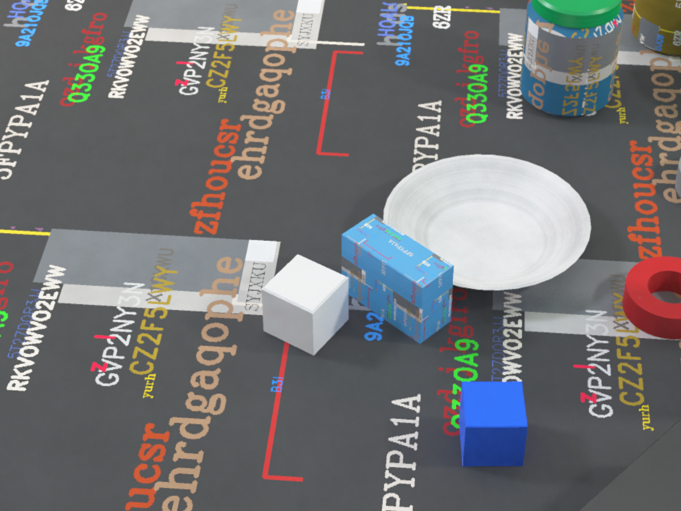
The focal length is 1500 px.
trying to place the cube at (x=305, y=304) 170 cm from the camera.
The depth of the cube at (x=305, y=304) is 95 cm.
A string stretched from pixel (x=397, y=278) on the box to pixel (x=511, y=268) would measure 11 cm.
